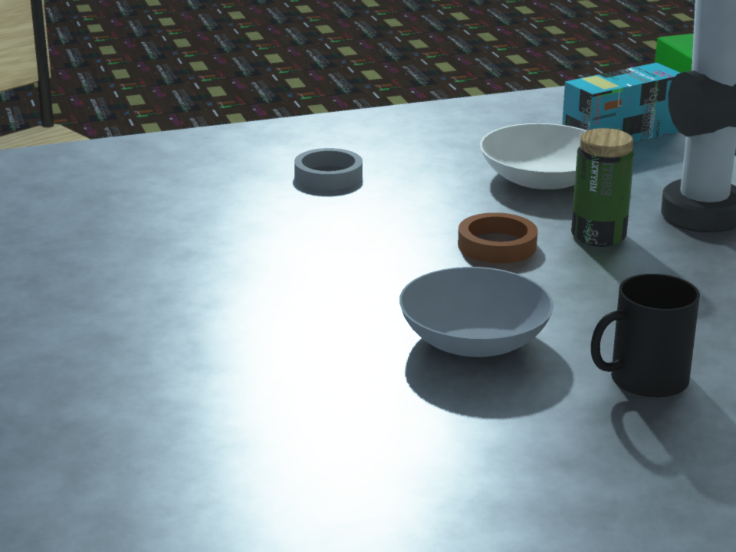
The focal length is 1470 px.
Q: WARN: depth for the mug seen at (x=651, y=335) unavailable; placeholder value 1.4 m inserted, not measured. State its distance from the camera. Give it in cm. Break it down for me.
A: True span ~ 10.7 cm
Opposite edges: (595, 328), (694, 340)
Apparent span = sqrt((694 - 595)**2 + (340 - 328)**2) = 100 px
Distance = focal length * true span / apparent span = 1470 * 10.7 / 100 = 157.3 cm
